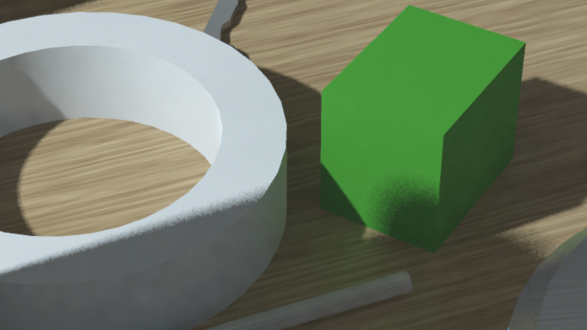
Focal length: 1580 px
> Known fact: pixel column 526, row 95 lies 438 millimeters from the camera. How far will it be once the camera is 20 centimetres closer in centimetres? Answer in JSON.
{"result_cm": 23.8}
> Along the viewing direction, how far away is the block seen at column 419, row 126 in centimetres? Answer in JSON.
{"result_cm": 36.7}
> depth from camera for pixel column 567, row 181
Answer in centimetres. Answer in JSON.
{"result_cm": 40.9}
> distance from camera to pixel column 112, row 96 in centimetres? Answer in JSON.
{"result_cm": 42.6}
